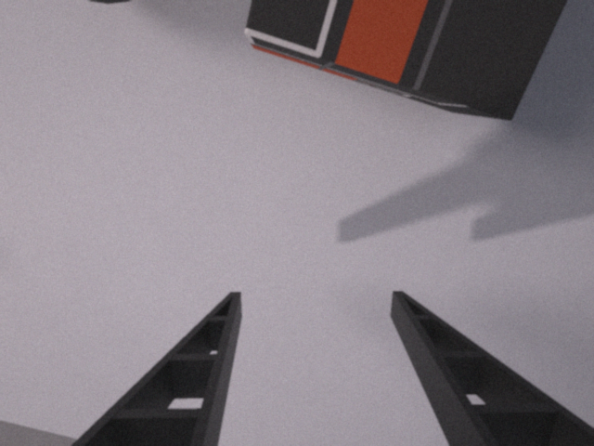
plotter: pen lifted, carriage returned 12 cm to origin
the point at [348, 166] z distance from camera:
14 cm
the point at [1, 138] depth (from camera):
13 cm
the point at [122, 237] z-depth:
14 cm
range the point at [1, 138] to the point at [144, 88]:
5 cm
